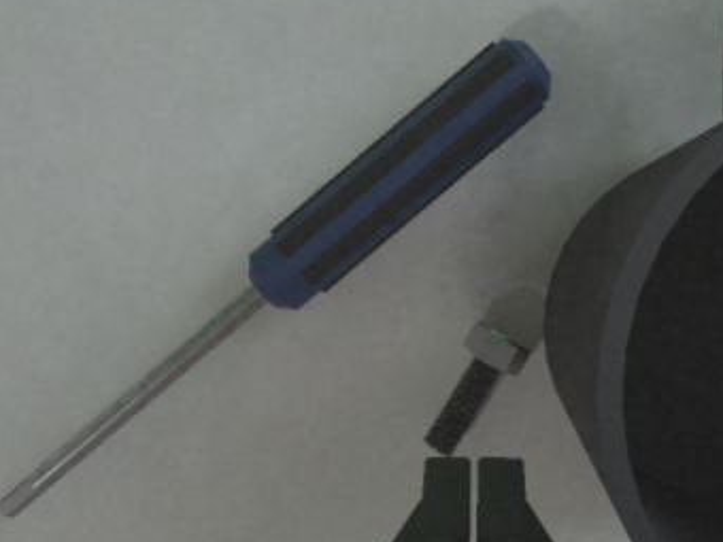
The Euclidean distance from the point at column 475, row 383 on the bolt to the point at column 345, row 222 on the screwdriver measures 46 mm.
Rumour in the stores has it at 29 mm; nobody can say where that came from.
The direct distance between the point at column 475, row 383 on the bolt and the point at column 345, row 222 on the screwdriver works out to 46 mm.
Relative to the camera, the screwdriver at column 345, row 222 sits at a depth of 187 mm.
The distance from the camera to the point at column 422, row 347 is 202 mm.
